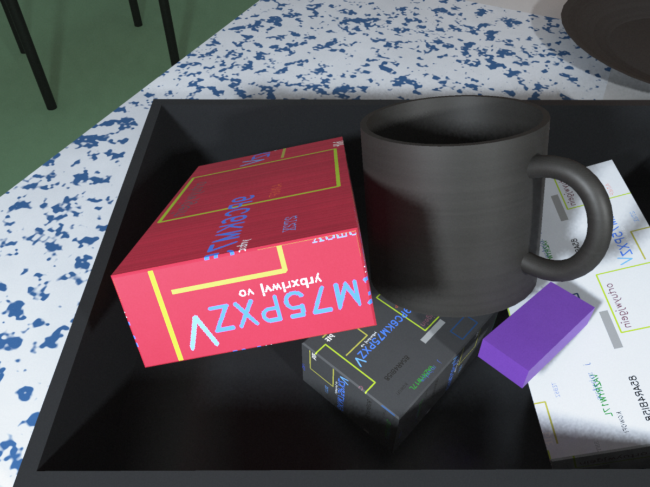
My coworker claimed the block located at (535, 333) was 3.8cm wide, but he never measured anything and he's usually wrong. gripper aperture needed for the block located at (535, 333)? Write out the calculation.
Distance from the camera: about 27.6 cm
Opposite edges: (516, 311), (557, 353)
Size in the image = sqrt((557 - 516)^2 + (353 - 311)^2) = 59 px
Focal length: about 580 px
Real size = distance from the camera * size in the image / focal length = 27.6 * 59 / 580 = 2.8 cm
